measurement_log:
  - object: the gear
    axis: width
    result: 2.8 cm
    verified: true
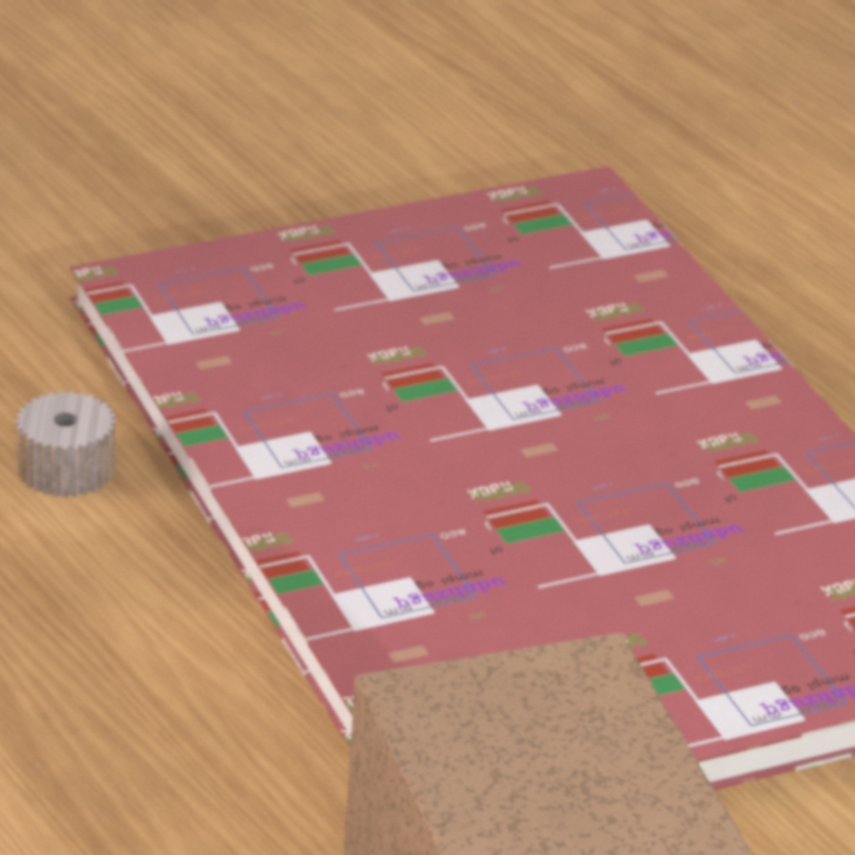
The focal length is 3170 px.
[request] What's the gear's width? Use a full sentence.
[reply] The span of the gear from edge to edge is 2.8 cm.
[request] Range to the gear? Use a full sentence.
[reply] The gear is at a depth of 89.2 cm.
